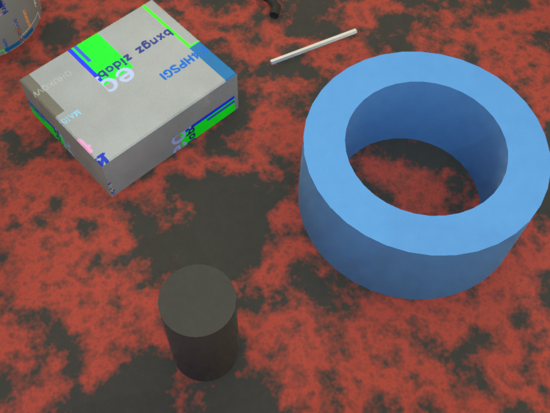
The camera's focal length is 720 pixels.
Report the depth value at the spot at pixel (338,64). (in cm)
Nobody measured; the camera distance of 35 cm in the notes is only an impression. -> 42.5
